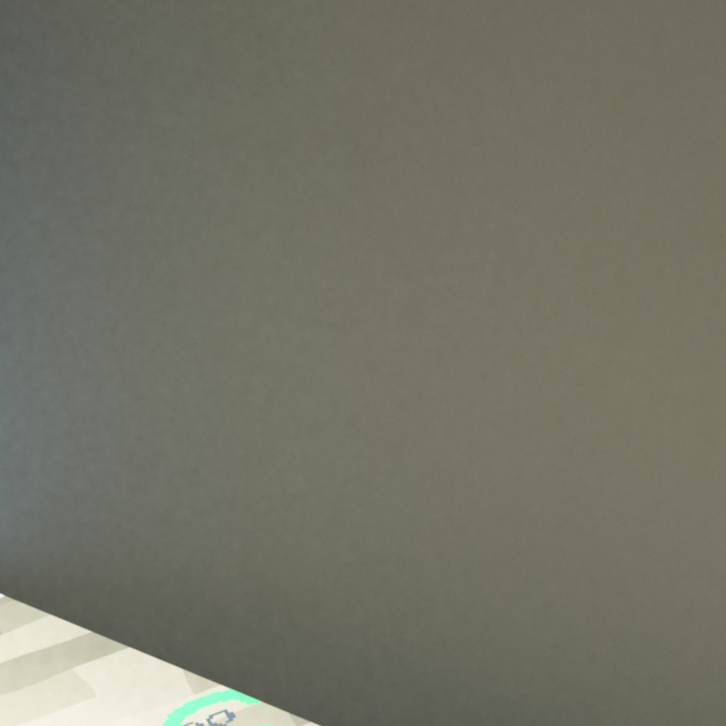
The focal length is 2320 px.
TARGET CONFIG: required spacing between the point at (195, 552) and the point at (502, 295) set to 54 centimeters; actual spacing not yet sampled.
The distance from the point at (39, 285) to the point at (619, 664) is 13 centimeters.
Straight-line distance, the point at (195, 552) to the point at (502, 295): 11 centimeters.
